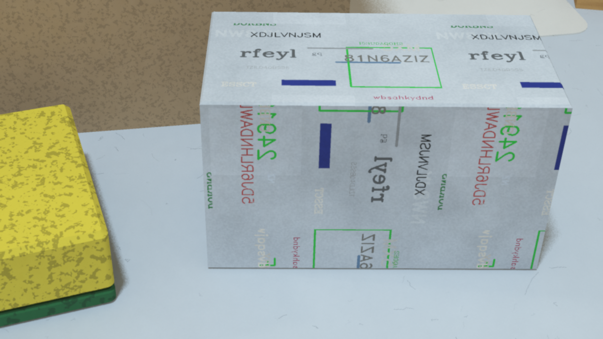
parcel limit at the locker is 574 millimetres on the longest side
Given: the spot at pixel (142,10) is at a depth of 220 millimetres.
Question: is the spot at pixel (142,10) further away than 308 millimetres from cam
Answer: no

